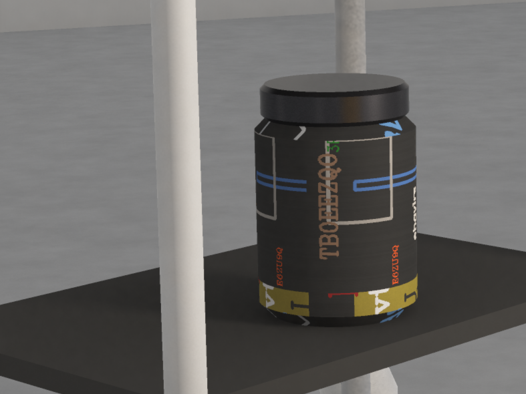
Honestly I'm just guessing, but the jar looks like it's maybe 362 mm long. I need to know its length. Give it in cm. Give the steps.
Distance ~ 85.7 cm
Edge pixels: (333, 73), (339, 326)
Apparent size = sqrt((339 - 333)**2 + (326 - 73)**2) = 253 px
Focal length ~ 1960 px
True size = distance * apparent size / focal length = 85.7 * 253 / 1960 = 11.1 cm
